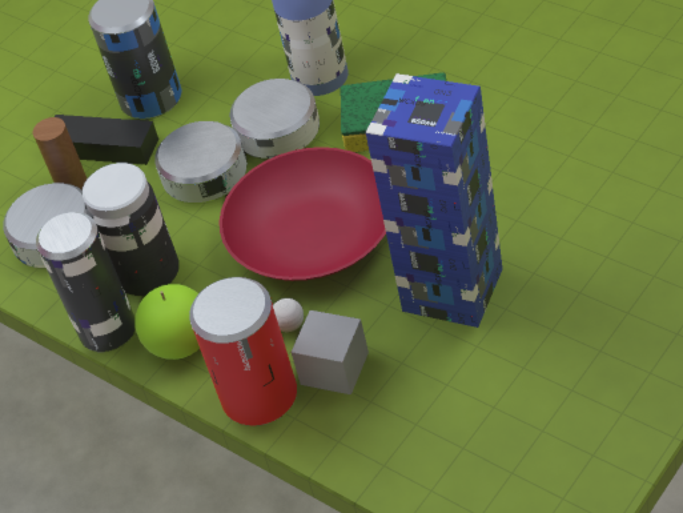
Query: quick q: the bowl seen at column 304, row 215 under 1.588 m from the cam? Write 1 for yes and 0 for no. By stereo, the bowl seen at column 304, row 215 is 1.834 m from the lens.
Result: 0
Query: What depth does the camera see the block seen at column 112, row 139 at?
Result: 1.942 m
